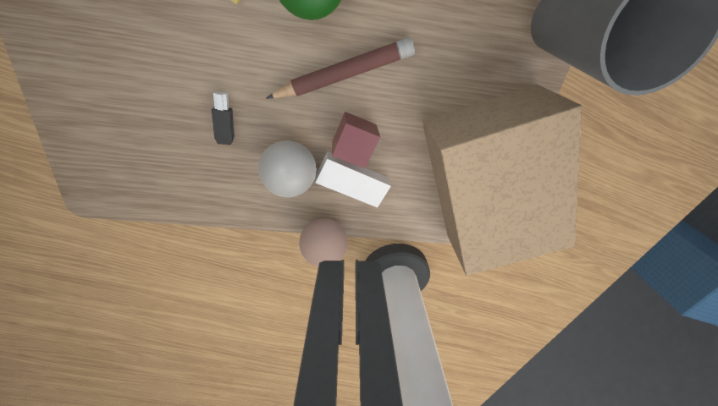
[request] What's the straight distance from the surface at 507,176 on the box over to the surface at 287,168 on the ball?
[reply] Around 20.3 cm.
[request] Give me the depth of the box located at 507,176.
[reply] 31 cm from the camera.
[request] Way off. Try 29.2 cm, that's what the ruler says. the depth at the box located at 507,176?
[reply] It's 29.2 cm, as stated.
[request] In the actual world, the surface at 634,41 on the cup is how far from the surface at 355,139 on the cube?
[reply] It comes to 22.3 cm.
